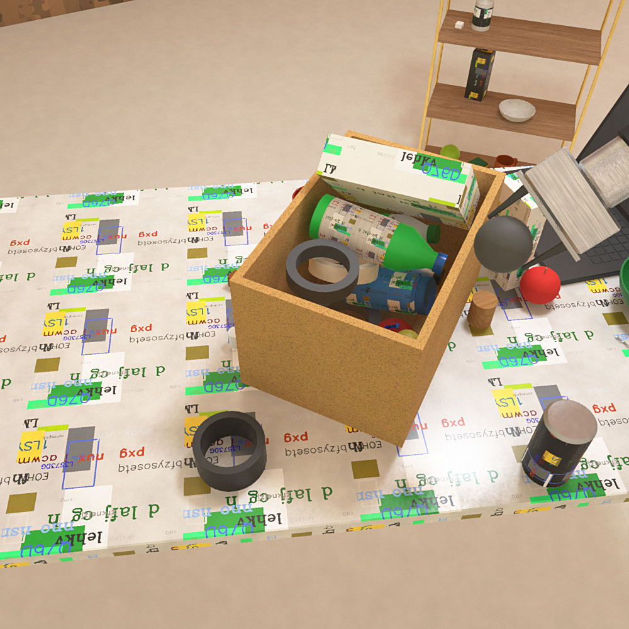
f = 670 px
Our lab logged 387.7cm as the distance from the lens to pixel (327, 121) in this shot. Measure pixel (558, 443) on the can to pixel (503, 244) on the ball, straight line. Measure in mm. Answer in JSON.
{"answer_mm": 342}
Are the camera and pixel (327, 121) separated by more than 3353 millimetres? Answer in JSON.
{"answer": true}
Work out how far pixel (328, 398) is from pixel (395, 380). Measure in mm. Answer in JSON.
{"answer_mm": 170}
